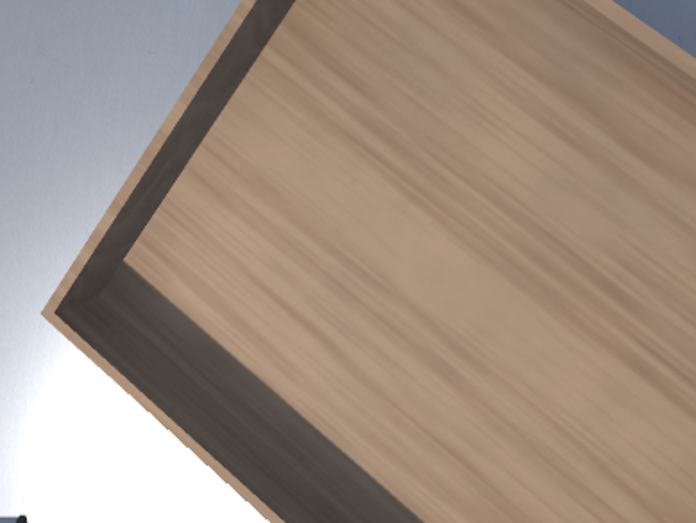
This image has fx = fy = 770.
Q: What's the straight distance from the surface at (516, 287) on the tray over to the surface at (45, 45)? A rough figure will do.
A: 26 centimeters
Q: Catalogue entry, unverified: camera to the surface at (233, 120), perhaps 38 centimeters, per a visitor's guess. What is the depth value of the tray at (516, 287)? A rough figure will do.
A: 33 centimeters
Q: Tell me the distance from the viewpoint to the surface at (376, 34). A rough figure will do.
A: 33 centimeters
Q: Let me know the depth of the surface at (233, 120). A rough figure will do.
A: 35 centimeters
